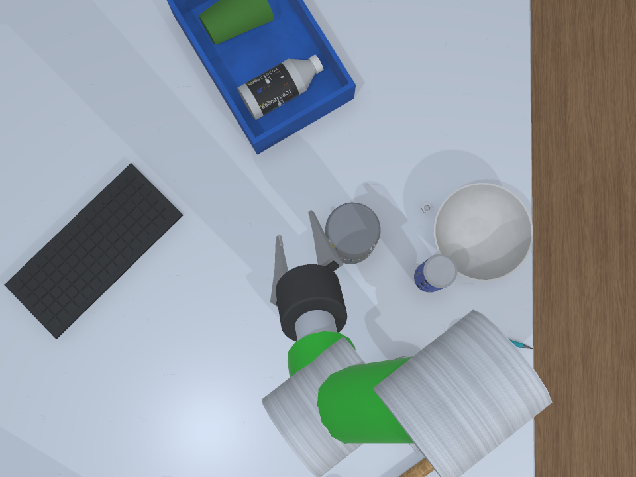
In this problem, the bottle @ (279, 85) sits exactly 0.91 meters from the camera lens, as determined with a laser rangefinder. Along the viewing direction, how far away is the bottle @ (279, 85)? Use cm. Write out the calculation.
Distance ≈ 91.0 cm (as stated)
No estimate is needed, so the answer is 91.0 cm.
